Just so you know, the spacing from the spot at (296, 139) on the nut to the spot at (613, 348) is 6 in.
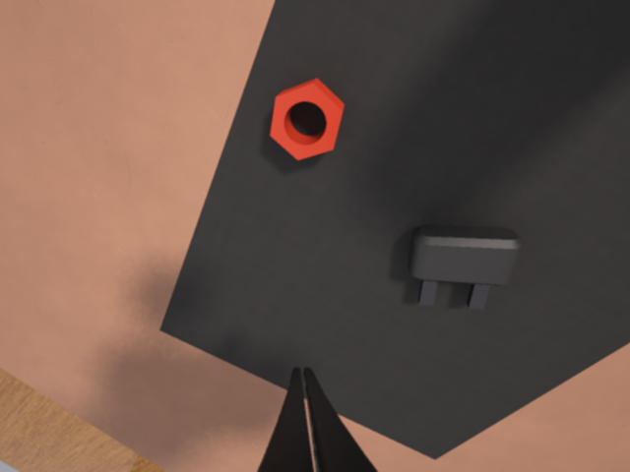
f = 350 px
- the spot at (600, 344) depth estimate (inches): 6.1
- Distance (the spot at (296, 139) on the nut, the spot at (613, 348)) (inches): 6
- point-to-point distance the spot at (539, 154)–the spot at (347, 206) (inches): 2.4
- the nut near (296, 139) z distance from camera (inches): 4.6
